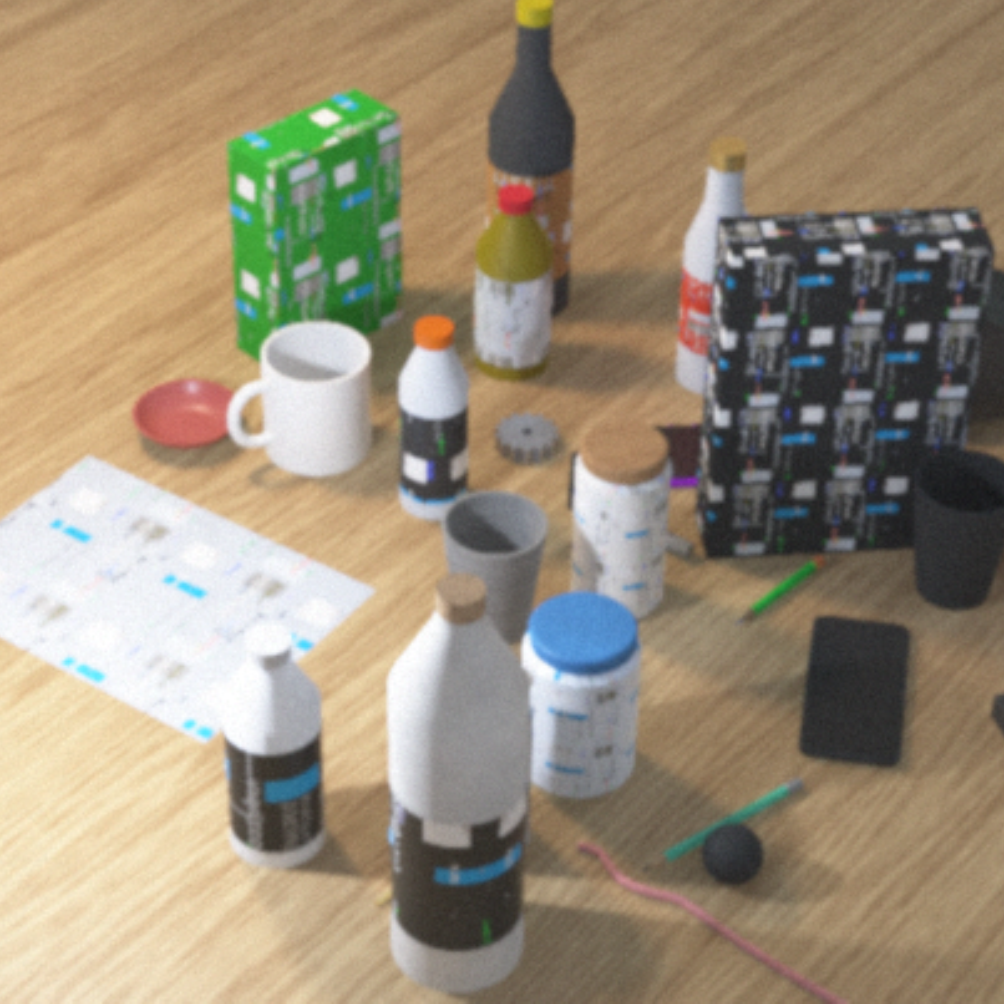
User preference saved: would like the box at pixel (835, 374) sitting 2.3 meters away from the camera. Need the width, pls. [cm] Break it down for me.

Distance from the camera ≈ 201.5 cm
Edges: (705, 371), (971, 392)
Apparent size = √((971 - 705)² + (392 - 371)²) = 267 px
Focal length ≈ 2640 px
True size = distance from the camera × apparent size / focal length = 201.5 × 267 / 2640 = 20.4 cm
